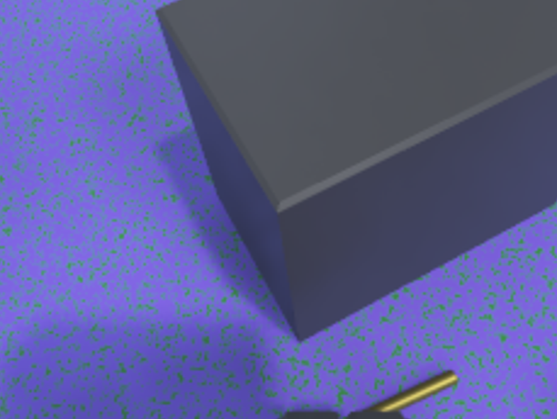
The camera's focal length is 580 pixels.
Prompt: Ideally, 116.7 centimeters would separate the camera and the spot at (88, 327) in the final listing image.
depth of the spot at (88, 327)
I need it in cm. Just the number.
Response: 14.9

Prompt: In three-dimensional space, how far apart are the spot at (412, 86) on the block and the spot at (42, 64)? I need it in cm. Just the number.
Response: 14.6

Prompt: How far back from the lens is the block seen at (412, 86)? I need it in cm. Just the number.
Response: 9.1

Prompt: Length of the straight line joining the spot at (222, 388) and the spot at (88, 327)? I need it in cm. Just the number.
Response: 3.9

